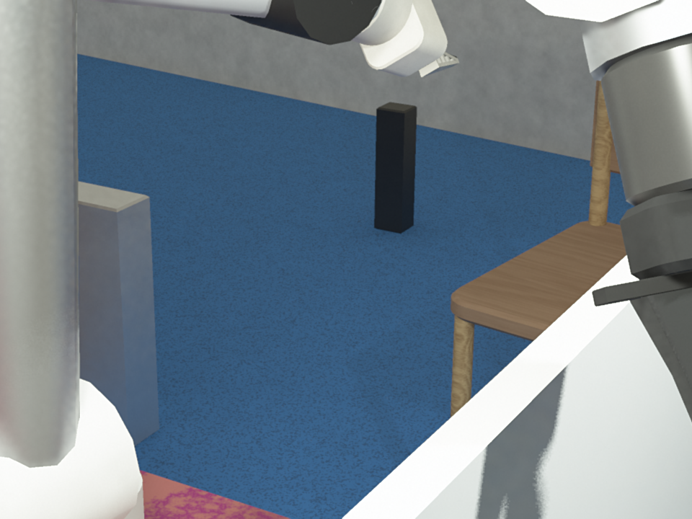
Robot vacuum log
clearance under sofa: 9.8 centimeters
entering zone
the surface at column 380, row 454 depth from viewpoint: 248.2 centimeters
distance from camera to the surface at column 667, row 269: 48.3 centimeters
